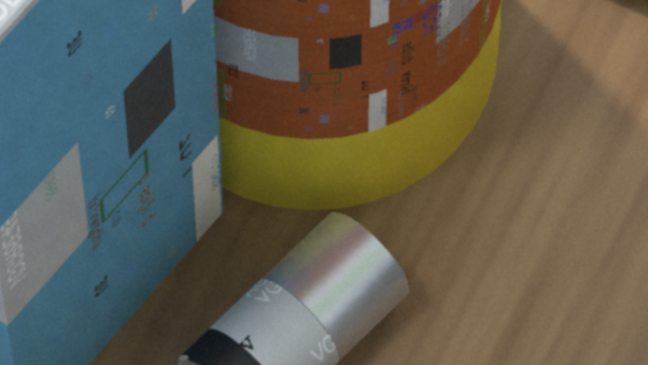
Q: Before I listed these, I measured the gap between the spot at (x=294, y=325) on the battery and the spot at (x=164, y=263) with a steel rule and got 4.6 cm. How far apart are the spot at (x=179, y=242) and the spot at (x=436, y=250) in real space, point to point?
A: It comes to 6.8 cm.
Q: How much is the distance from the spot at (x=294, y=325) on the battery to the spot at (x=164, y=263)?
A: It comes to 4.6 cm.
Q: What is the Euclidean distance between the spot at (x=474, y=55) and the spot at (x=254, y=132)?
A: Straight line: 6 cm.
